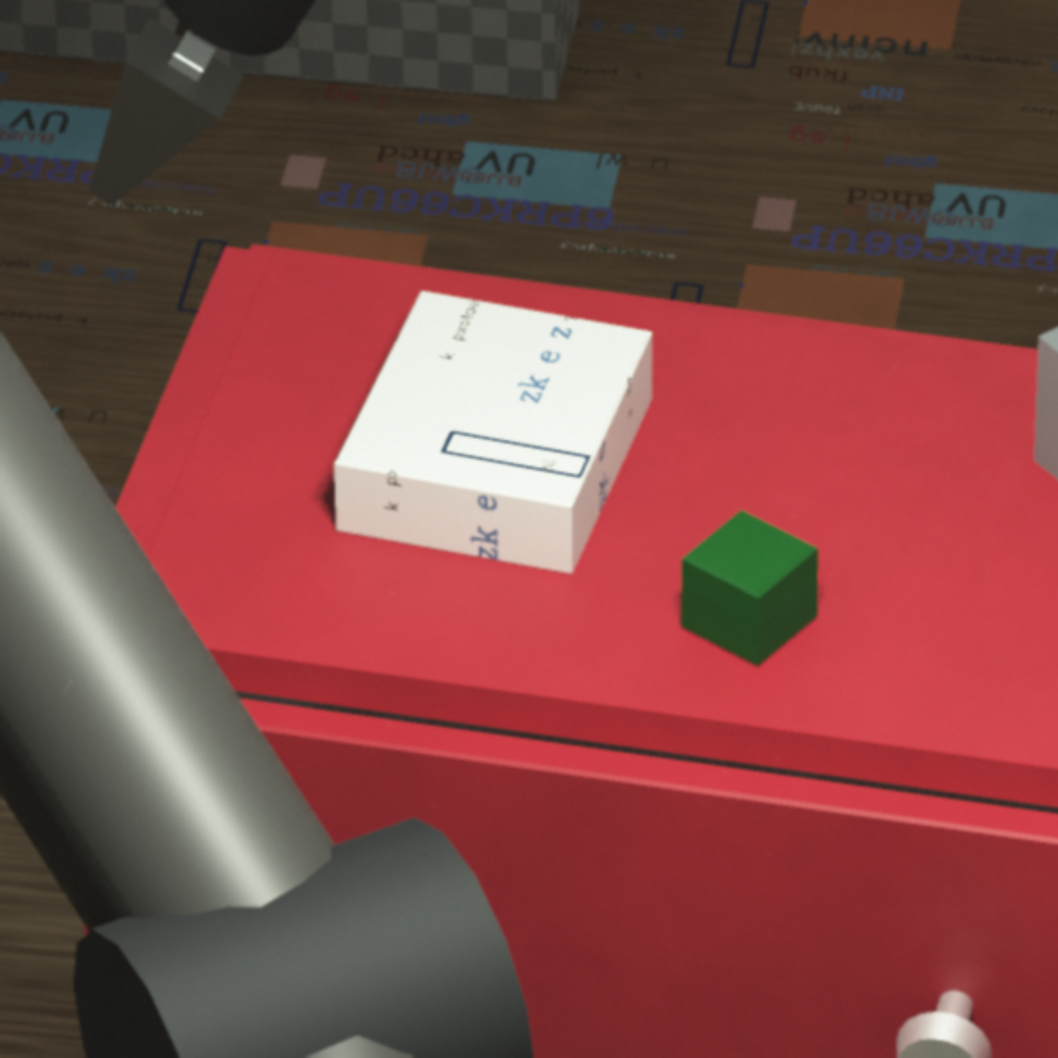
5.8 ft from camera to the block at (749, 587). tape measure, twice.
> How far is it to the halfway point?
2.9 ft.
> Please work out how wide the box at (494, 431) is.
About 0.2 ft.
